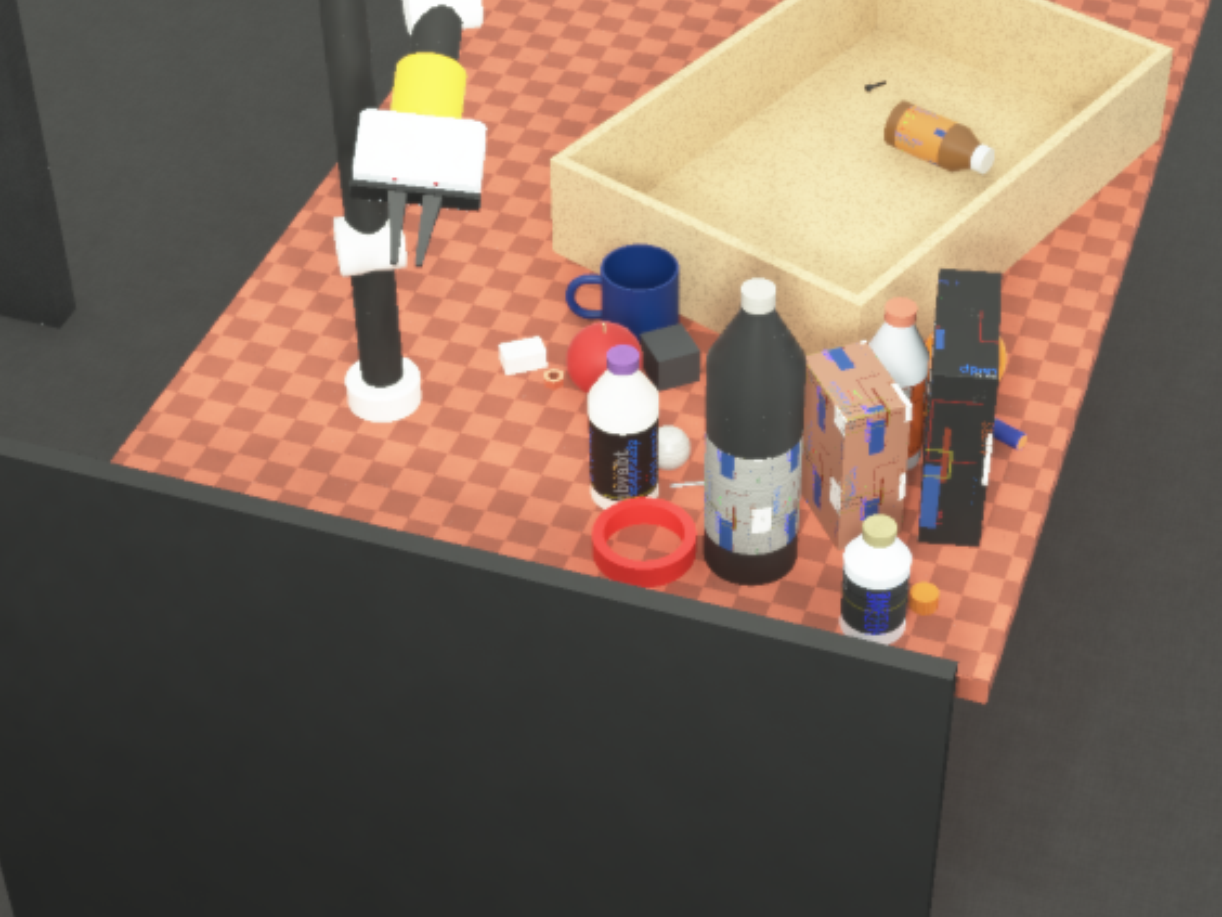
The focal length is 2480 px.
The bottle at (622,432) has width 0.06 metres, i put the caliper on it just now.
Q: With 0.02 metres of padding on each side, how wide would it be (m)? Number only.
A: 0.1
